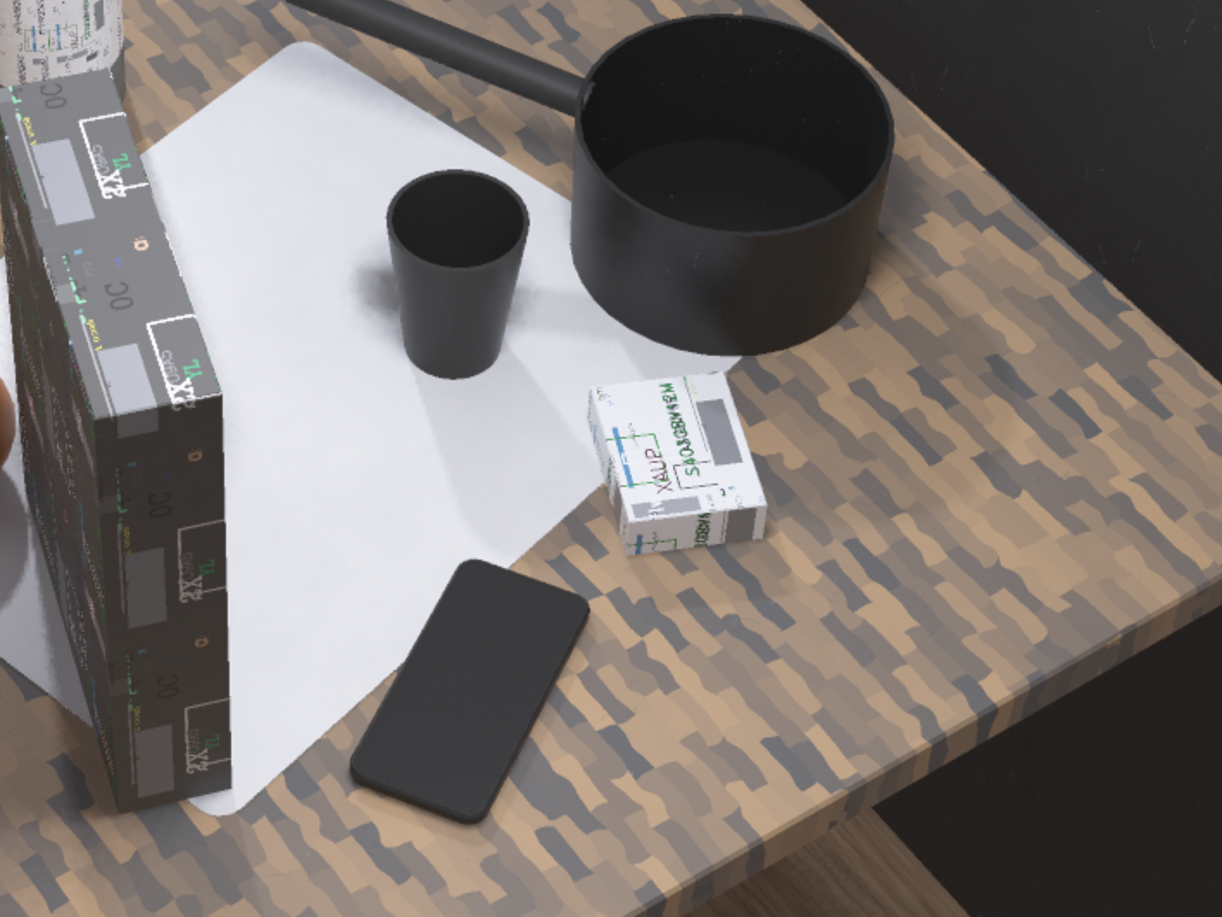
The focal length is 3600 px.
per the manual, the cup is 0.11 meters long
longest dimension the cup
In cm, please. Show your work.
Real span ~ 11.0 cm (your figure)
So the length is 11.0 cm.
